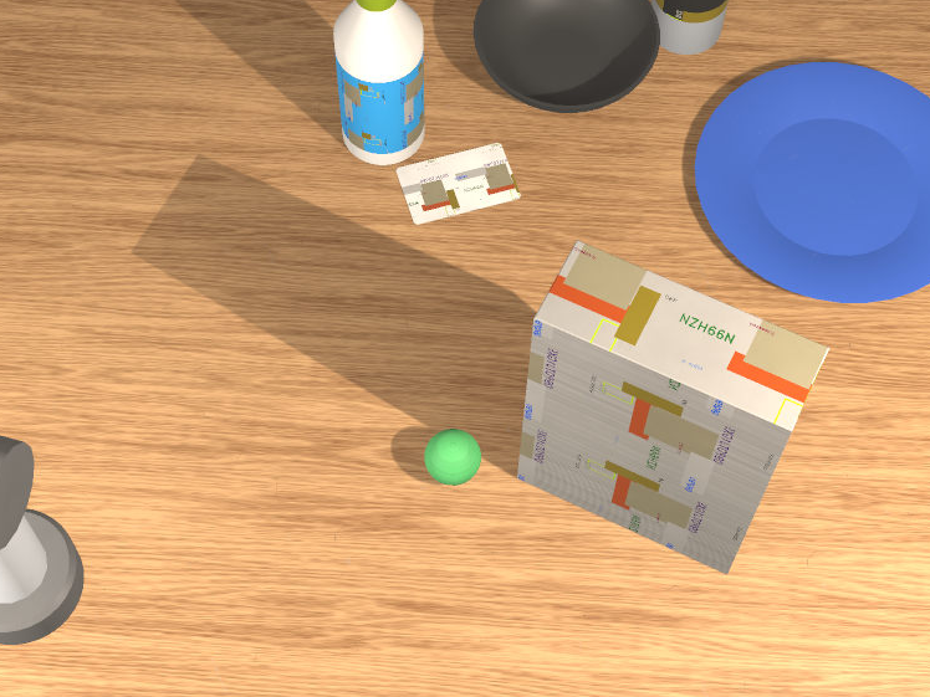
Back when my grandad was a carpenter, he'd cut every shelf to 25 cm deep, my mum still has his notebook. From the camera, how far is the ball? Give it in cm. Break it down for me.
Real size ≈ 3.9 cm
Edges: (424, 457), (480, 457)
Apparent size = 480 − 424 = 56 px
Focal length ≈ 1660 px
Distance from the camera = focal length × real size / apparent size = 1660 × 3.9 / 56 = 115.6 cm
